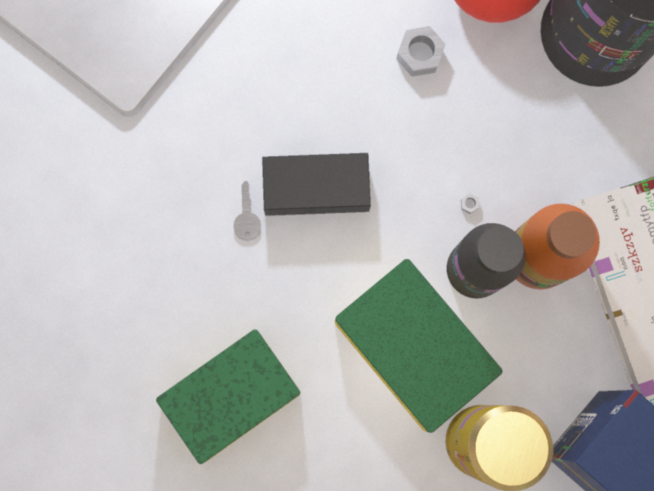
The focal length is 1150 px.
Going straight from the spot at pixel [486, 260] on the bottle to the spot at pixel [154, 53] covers 30.6 cm.
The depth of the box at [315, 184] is 84 cm.
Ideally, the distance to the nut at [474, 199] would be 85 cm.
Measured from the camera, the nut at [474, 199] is 86.4 cm away.
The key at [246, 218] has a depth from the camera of 86 cm.
